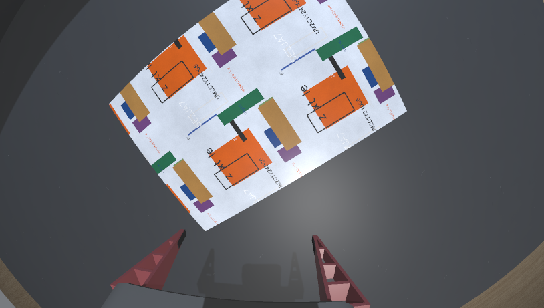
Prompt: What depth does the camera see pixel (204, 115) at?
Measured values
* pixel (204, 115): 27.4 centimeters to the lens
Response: 27.4 centimeters

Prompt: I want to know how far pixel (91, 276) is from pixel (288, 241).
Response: roughly 40.7 centimeters

